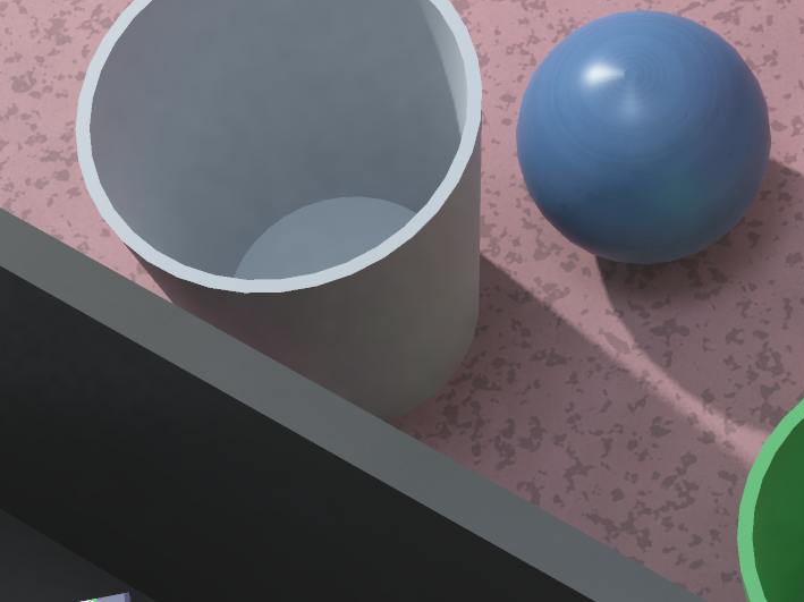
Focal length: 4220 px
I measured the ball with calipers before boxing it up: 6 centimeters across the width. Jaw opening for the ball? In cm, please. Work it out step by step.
Real size ~ 6.0 cm (as stated)
So the width is 6.0 cm.
